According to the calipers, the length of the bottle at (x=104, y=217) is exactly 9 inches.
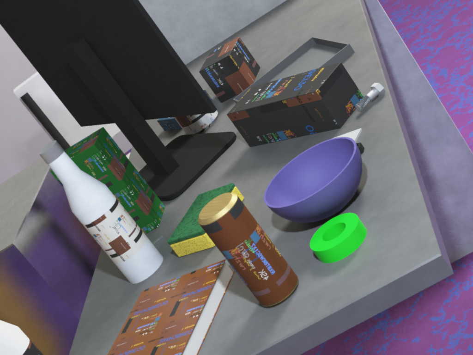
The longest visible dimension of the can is 5 inches.
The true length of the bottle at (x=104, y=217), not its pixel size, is 9 inches.
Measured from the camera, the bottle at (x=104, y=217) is 52 inches away.
